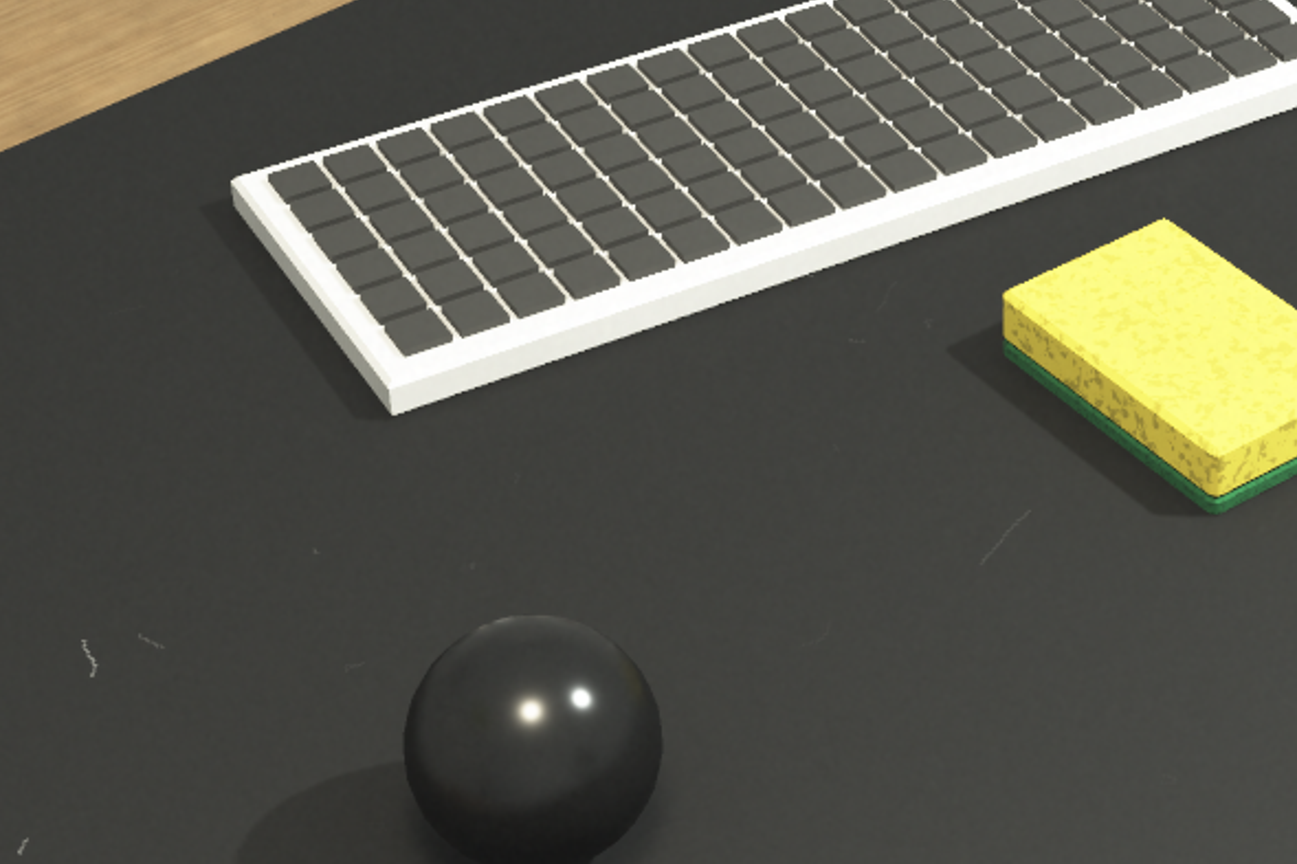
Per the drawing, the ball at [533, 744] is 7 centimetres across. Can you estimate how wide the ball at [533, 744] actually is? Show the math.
True size = 7.0 cm, as given
So the width is 7.0 cm.
